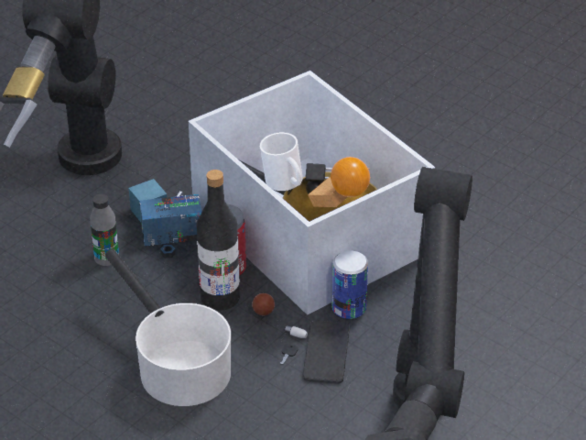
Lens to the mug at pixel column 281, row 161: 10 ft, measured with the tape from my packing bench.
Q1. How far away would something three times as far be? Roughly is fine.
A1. 30 ft

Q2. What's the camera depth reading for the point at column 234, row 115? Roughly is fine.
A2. about 10 ft

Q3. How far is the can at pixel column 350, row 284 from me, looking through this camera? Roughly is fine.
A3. about 10 ft

